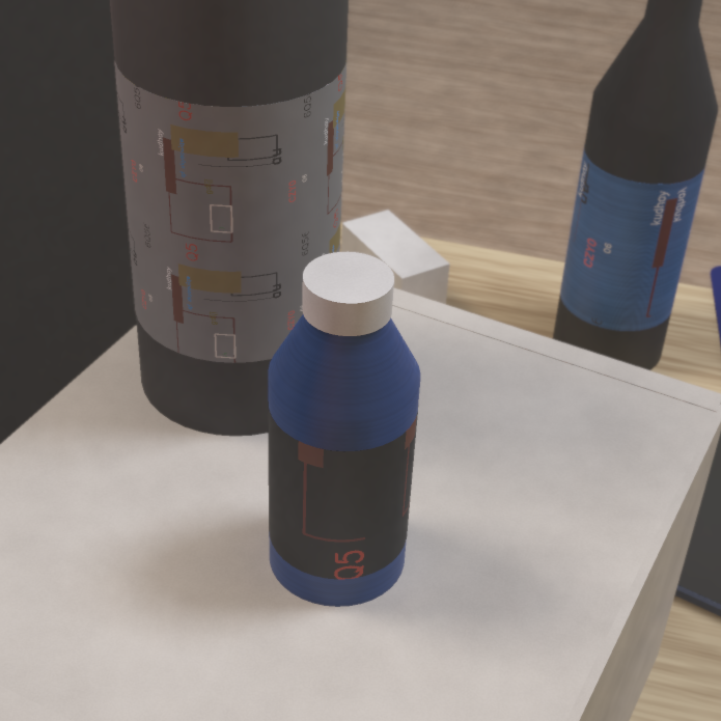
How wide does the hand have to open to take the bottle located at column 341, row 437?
2 in
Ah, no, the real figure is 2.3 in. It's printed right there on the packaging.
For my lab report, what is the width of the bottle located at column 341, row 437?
2.3 in
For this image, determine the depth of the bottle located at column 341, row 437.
19.7 in
